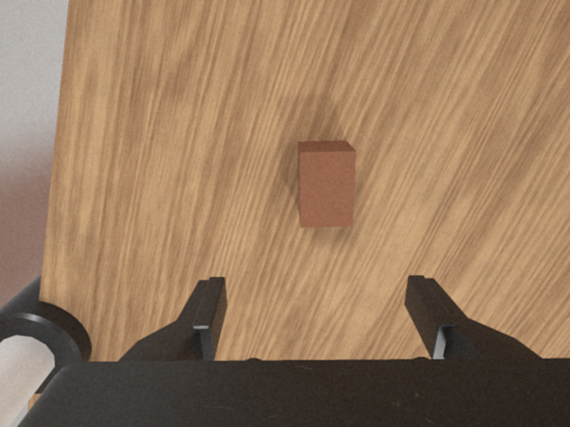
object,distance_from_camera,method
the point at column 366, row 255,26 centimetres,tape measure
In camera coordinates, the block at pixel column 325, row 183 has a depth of 20.4 centimetres.
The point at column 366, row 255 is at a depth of 26 centimetres.
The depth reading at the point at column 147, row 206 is 24.5 centimetres.
